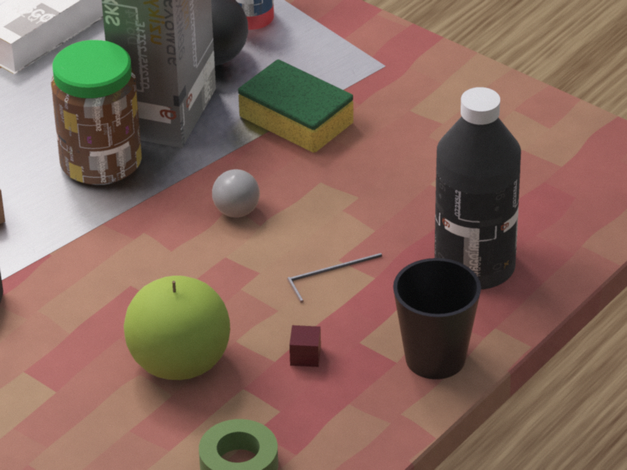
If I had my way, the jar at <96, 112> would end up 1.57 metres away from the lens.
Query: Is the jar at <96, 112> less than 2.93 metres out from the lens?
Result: Yes.
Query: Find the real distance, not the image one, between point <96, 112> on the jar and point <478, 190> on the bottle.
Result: 0.34 metres.
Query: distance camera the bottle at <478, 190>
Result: 1.9 metres.
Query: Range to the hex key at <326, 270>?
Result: 1.98 metres.
